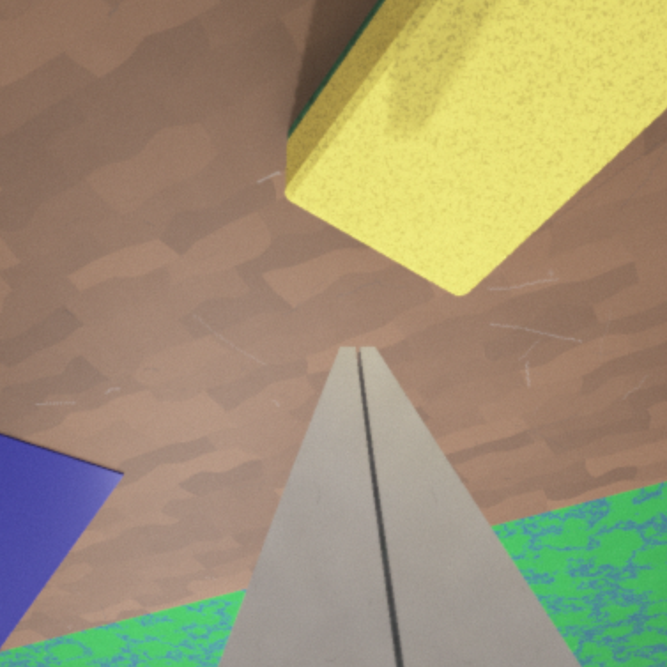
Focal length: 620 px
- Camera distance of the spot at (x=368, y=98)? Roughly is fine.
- 14 cm
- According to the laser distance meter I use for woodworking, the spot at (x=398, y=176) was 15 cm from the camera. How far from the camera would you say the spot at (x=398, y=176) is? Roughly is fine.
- 15 cm
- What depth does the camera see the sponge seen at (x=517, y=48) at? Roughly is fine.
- 13 cm
